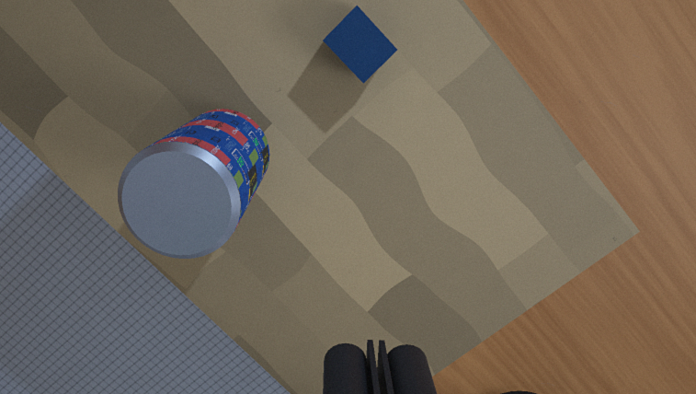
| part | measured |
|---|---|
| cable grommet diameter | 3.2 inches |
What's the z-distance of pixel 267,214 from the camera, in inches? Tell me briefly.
Pixel 267,214 is at a depth of 15.8 inches.
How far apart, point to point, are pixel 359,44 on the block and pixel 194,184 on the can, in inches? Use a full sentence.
The direct distance between pixel 359,44 on the block and pixel 194,184 on the can works out to 5.4 inches.
